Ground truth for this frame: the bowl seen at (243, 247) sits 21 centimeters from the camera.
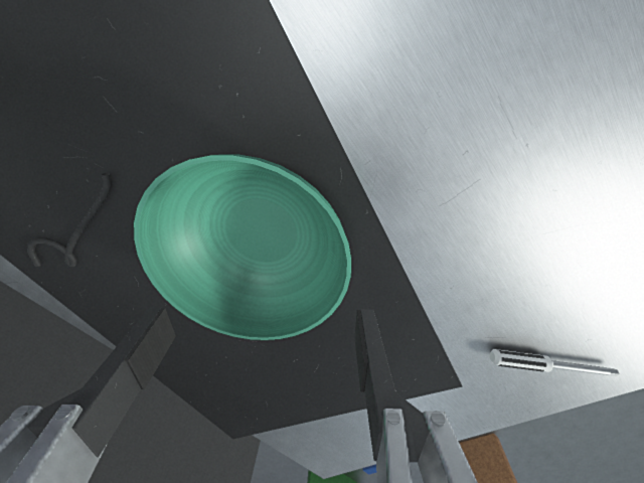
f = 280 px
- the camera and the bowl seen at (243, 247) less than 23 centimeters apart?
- Yes.
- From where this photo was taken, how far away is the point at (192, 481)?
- 44 centimeters.
